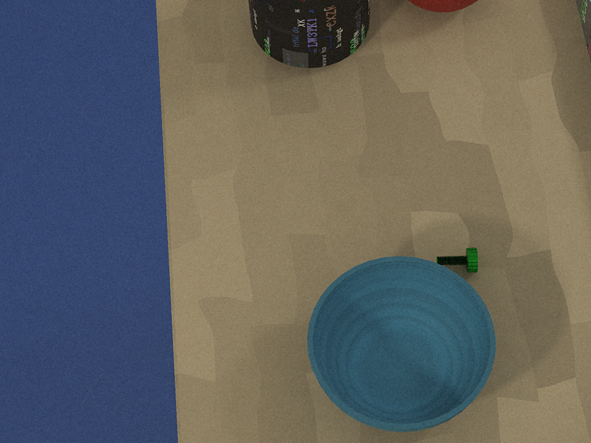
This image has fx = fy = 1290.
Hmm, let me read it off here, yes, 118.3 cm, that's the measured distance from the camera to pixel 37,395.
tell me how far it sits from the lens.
118.3 cm.
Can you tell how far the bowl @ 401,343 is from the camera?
Roughly 60.6 cm.
